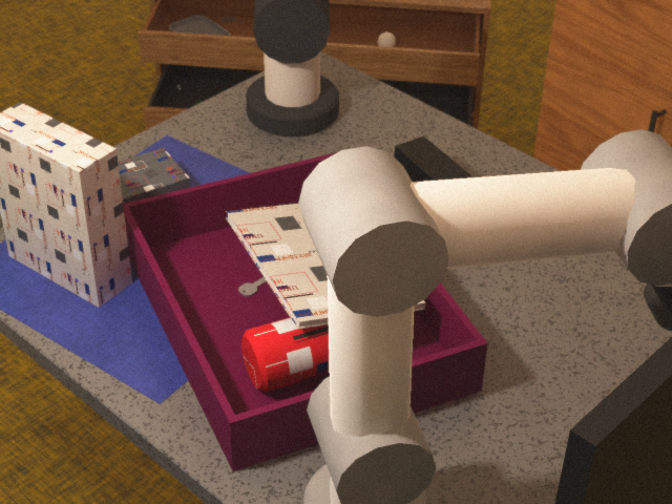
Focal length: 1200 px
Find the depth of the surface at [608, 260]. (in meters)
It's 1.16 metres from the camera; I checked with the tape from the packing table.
1.16 metres
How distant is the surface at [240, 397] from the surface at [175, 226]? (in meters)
Approx. 0.22 metres
